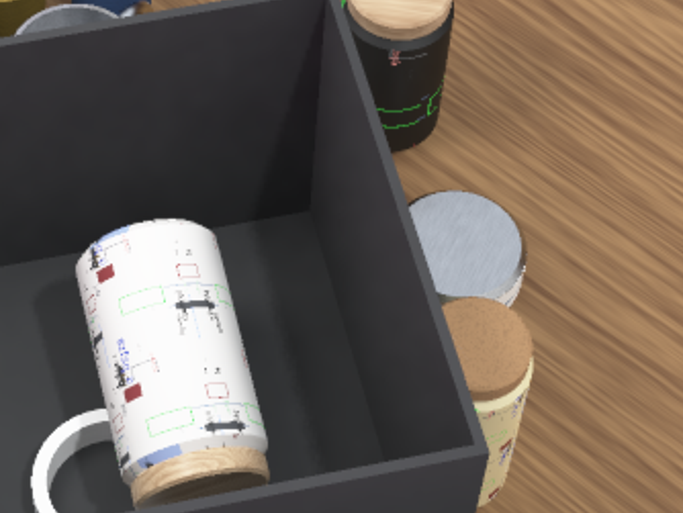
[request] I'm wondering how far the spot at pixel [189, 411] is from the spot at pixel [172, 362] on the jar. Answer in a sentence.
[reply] That's roughly 0.03 metres.
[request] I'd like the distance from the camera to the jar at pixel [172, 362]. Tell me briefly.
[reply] 1.2 metres.
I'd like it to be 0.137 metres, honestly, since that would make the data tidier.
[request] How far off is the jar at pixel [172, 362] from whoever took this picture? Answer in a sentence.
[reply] It's about 1.2 metres away.
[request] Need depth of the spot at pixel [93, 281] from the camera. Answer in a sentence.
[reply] The spot at pixel [93, 281] sits about 1.234 metres away.
